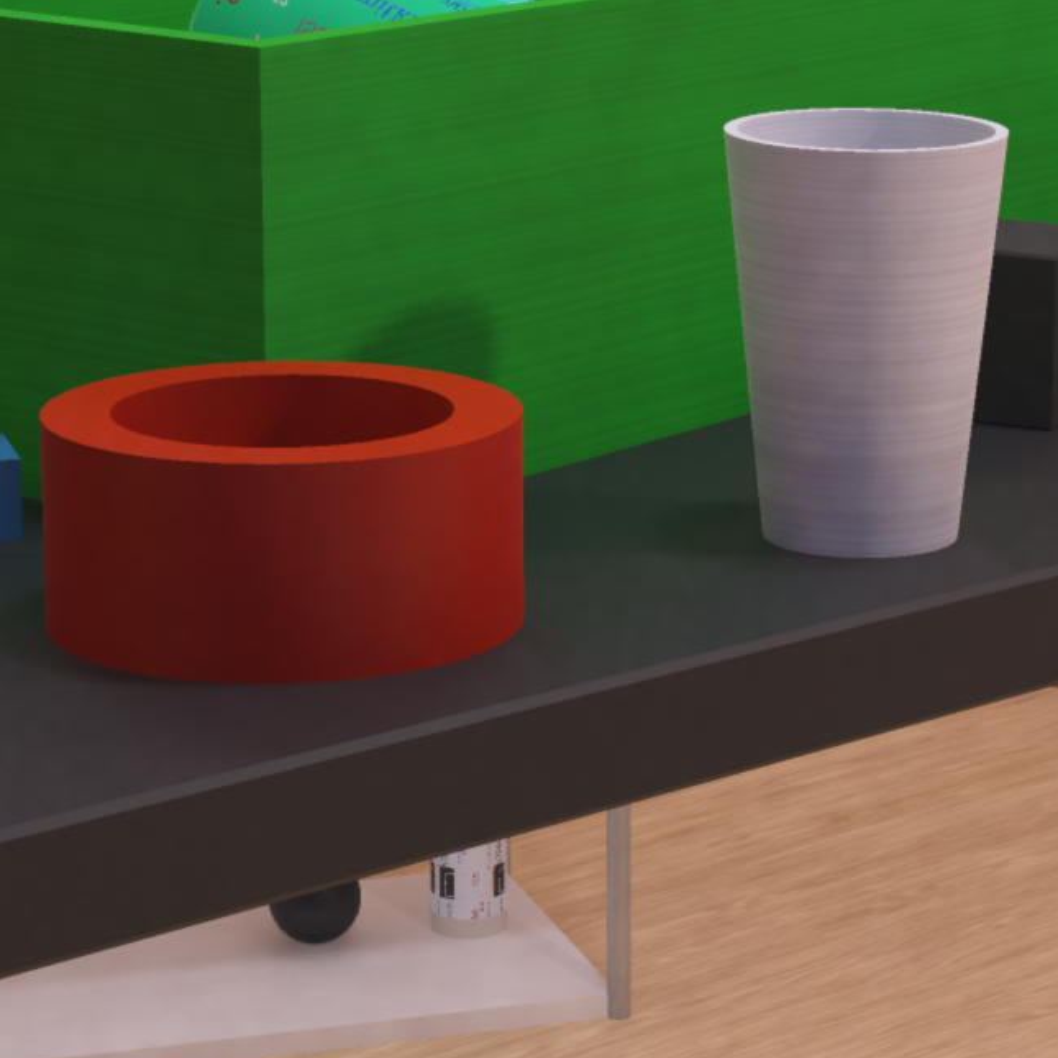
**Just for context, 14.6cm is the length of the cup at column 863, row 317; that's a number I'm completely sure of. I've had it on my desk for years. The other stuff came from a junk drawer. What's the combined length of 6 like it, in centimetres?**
87.6 centimeters.

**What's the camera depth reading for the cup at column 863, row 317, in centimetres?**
129.3 centimeters.

